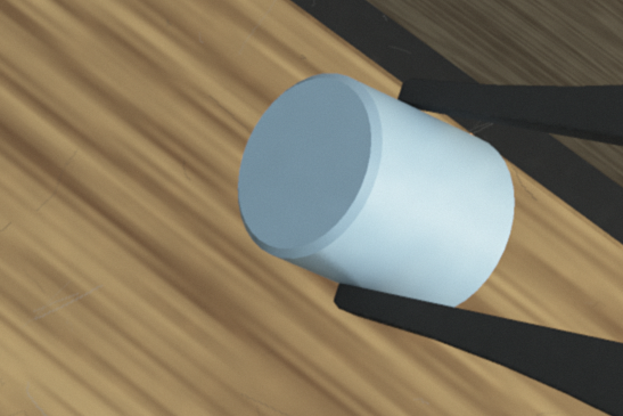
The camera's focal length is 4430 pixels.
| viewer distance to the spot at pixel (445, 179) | 27 inches |
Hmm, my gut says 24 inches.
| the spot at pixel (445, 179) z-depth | 27 inches |
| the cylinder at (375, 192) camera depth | 26 inches |
